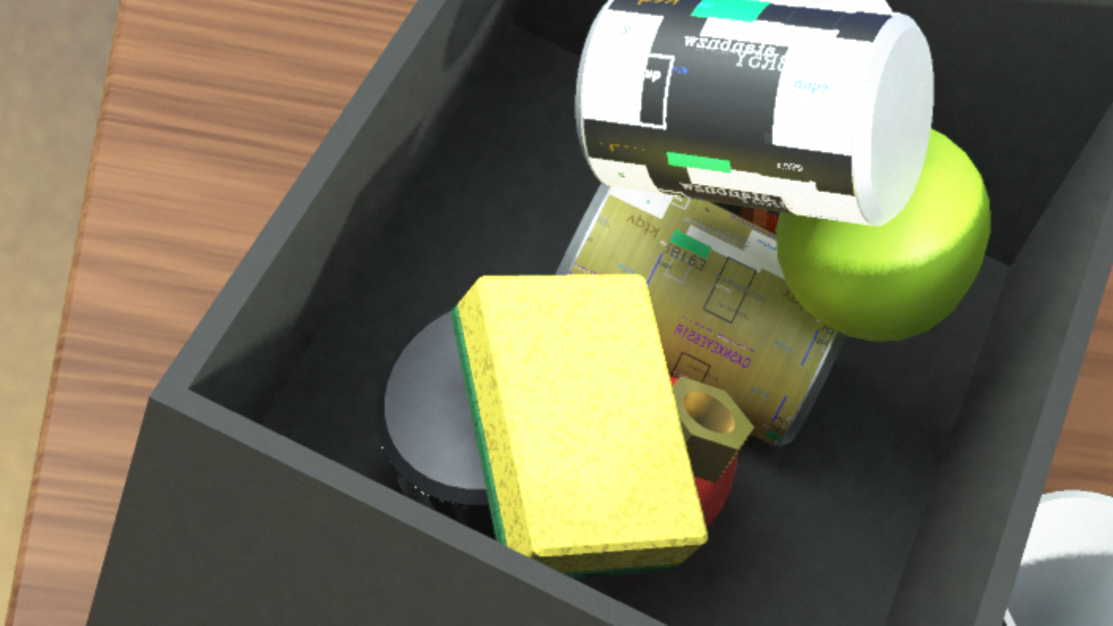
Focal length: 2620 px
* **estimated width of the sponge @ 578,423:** 6.9 cm
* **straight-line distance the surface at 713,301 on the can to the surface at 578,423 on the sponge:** 12.7 cm
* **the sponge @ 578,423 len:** 10.3 cm
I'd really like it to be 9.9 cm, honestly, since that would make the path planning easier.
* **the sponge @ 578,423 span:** 10.3 cm
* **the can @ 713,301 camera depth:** 99.2 cm
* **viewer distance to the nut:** 94.4 cm
